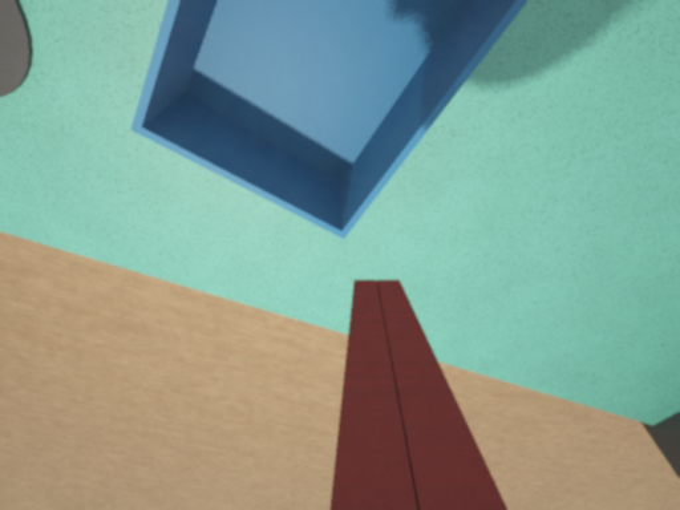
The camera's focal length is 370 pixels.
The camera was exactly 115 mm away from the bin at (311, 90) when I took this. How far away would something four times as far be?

460 mm

